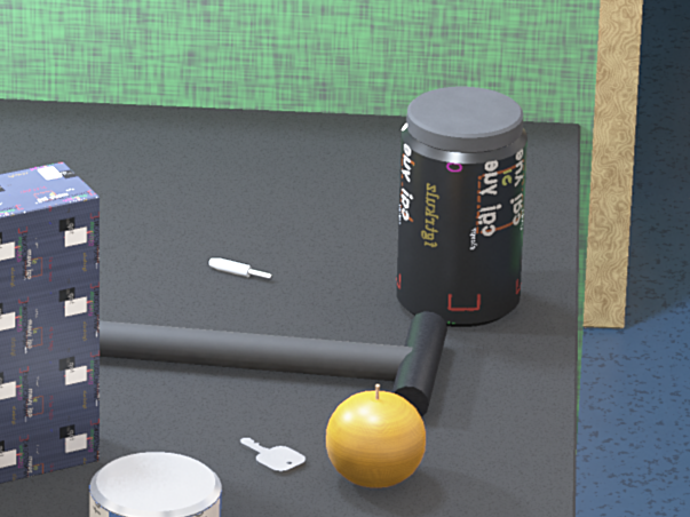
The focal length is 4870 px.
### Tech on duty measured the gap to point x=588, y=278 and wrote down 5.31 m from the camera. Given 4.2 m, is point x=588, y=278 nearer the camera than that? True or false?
False

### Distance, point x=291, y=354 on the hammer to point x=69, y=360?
I get 0.21 m.

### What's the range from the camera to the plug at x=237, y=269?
Depth: 3.49 m.

